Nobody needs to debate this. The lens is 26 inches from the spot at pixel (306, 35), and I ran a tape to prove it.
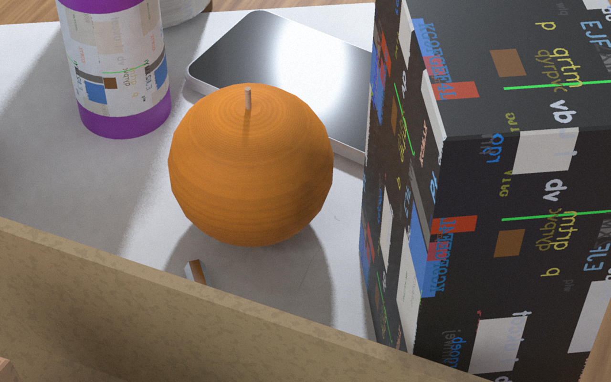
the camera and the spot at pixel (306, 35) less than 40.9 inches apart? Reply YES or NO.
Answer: YES
